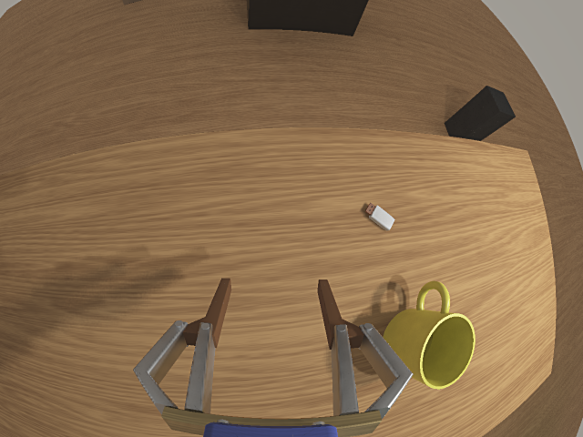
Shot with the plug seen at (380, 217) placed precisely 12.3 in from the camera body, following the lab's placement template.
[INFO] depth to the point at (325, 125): 46.4 in
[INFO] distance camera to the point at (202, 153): 12 in
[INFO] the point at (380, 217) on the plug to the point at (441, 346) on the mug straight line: 7.8 in
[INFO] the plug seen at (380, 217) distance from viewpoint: 12.3 in
